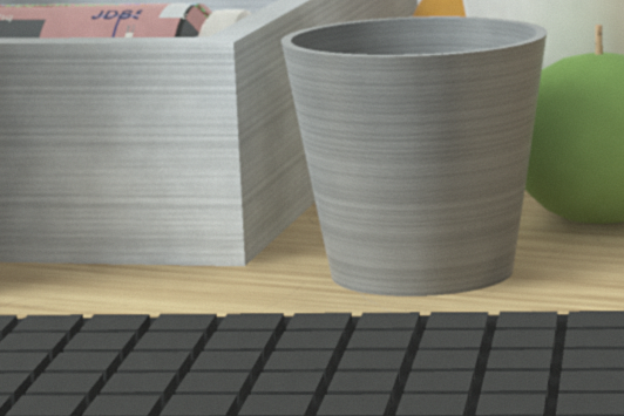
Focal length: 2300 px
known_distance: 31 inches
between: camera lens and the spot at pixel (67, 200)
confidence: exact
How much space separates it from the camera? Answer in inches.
31 inches from the camera.
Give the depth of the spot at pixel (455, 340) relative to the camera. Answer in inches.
The depth is 24 inches.
